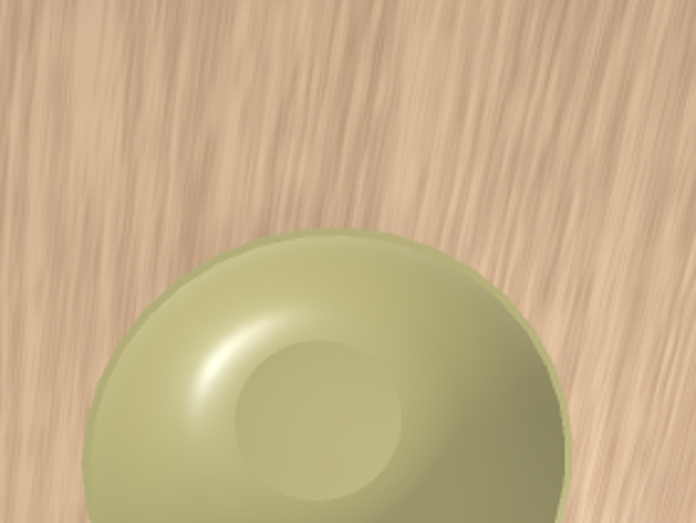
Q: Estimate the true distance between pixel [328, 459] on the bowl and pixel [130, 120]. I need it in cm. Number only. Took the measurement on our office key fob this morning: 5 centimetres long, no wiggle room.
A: 17.8
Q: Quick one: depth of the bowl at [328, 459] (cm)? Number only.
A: 33.1
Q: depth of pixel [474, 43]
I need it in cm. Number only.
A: 31.9
